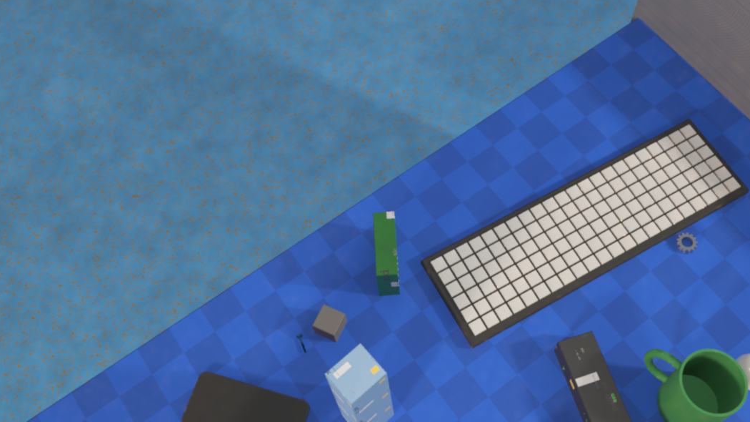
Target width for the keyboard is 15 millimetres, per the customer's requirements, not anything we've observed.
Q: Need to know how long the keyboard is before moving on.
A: 432 millimetres
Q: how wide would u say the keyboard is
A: 129 millimetres
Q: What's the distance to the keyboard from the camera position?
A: 1119 millimetres
